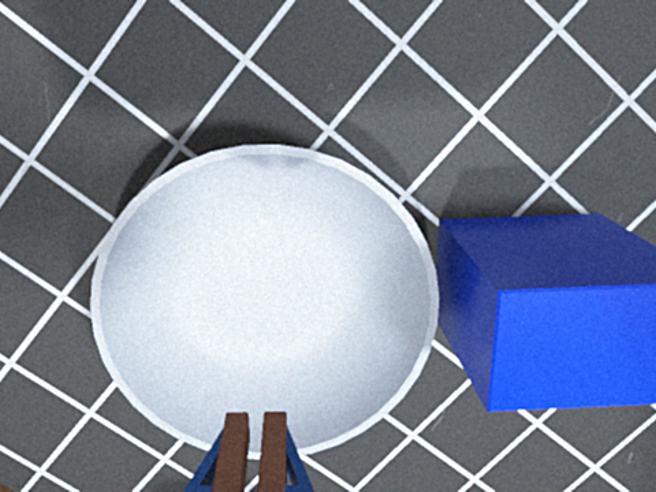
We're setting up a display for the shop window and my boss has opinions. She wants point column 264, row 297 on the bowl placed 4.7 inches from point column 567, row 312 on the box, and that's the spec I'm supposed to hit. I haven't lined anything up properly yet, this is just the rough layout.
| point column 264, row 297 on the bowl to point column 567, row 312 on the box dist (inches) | 4.4 |
